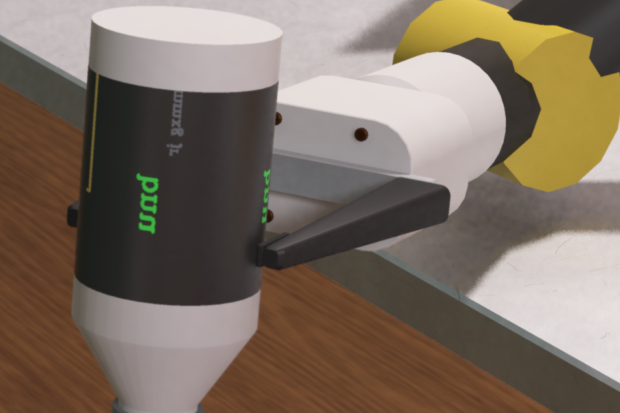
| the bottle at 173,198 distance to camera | 32.3 inches |
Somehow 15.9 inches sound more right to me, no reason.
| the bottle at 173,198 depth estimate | 32.3 inches |
